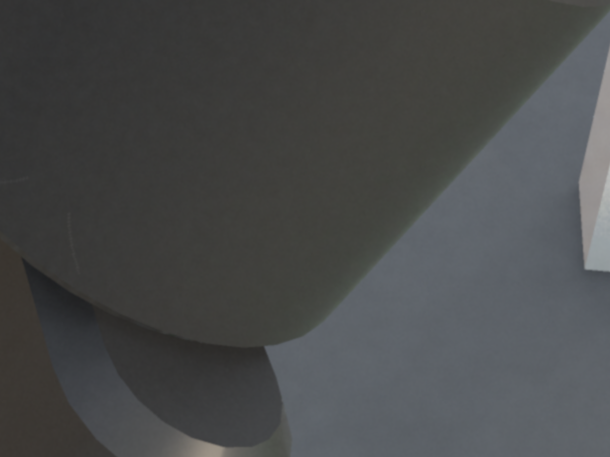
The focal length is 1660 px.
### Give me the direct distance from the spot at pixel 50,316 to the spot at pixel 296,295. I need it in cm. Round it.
about 3 cm

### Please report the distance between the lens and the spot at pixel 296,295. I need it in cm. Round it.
about 20 cm

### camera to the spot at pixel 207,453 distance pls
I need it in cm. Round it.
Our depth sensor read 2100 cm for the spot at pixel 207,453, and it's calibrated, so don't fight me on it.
That 2100 cm doesn't fit this picture. I'd estimate 19 cm.

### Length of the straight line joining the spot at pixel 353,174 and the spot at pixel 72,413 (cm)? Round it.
about 4 cm

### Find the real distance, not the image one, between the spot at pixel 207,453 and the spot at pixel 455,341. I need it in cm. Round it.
about 174 cm

